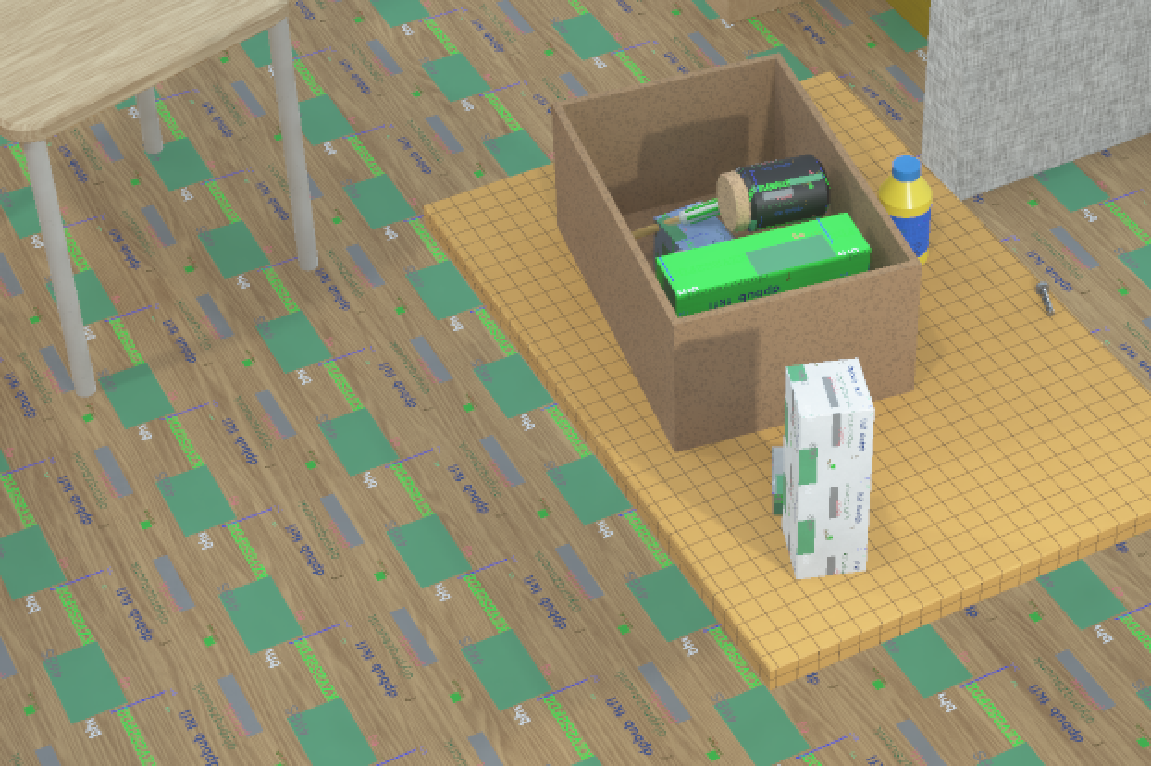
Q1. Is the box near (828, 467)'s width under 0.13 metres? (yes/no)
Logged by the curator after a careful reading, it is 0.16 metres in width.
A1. no

